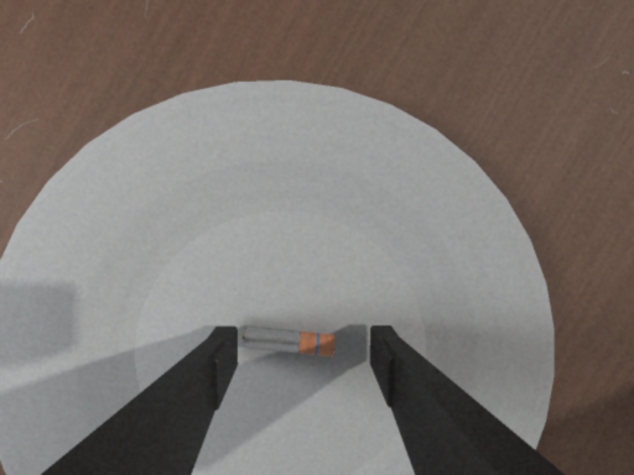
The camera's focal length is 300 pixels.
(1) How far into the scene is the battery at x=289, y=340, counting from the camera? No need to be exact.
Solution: 14 centimeters
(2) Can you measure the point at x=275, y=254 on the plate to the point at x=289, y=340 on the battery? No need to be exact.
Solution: 4 centimeters
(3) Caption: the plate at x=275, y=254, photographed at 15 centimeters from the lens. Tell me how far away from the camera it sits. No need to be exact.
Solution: 15 centimeters
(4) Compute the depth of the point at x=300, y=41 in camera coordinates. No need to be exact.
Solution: 15 centimeters
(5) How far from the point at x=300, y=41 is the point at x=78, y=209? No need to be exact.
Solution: 13 centimeters
